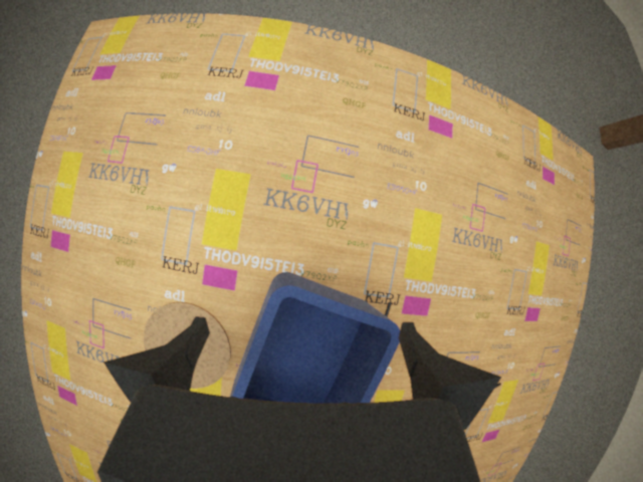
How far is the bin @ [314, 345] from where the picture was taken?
Somewhere near 25.4cm.
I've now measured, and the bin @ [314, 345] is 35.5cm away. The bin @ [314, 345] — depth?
You said it's 35.5cm.
